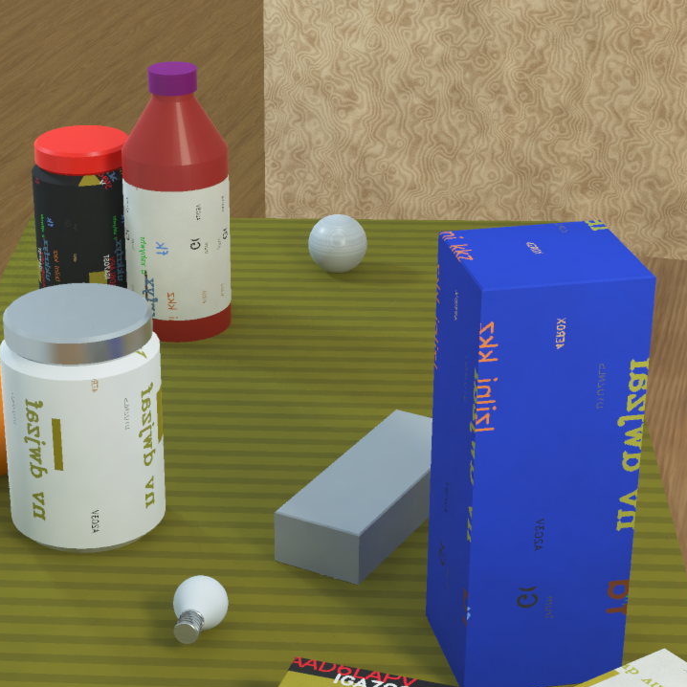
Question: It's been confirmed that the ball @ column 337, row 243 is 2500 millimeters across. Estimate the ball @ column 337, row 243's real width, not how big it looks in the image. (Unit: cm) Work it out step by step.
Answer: 2500 millimeters can't be right, so I'll go by the picture.
Depth: about 127.1 cm
Opposite edges: (309, 243), (365, 243)
Size in pixels = 365 - 309 = 56 px
Focal length: about 1880 px
Actual size = depth * size in pixels / focal length = 127.1 * 56 / 1880 = 3.8 cm
